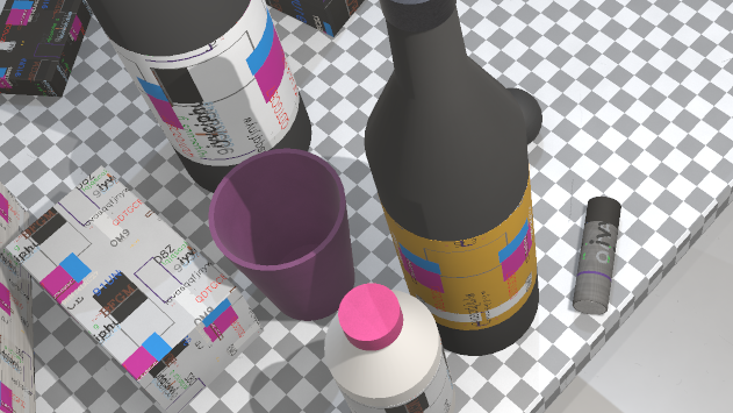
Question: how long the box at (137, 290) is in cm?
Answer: about 13.8 centimetres

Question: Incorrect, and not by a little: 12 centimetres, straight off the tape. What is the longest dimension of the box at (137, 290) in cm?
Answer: 12 centimetres

